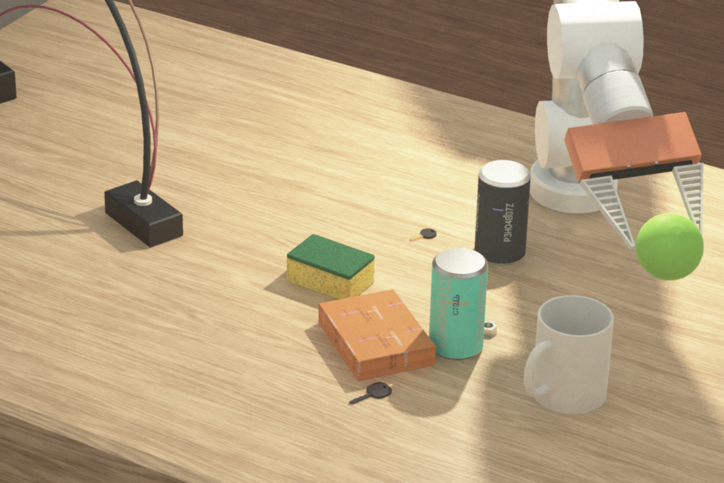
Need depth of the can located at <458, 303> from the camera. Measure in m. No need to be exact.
2.6m from the camera.
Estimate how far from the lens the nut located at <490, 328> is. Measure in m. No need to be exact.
Maybe 2.7m.
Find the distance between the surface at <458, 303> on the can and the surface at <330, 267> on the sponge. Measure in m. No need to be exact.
0.2m or so.
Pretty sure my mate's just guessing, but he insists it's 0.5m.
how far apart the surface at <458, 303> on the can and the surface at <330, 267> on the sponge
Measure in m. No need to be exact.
Approximately 0.2m.
